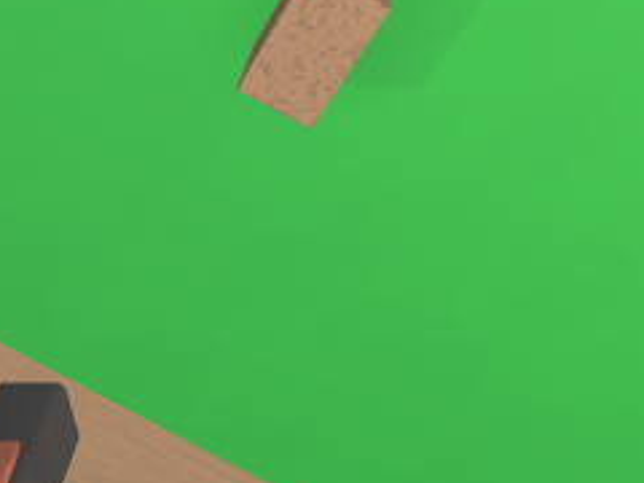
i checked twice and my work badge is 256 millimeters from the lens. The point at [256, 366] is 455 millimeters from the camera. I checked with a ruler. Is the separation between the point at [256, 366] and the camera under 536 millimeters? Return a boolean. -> true
